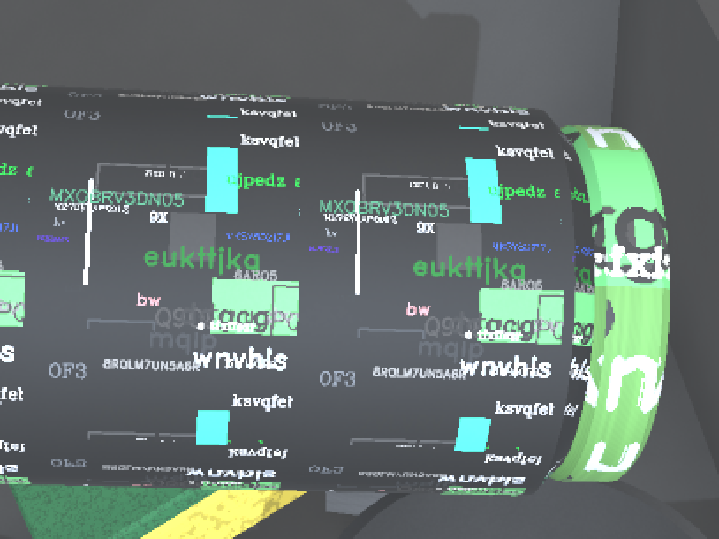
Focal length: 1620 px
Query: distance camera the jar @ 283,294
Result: 30.1 centimetres
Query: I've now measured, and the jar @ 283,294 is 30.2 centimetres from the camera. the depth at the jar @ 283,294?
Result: 30.2 centimetres
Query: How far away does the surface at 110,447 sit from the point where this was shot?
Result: 31.2 centimetres
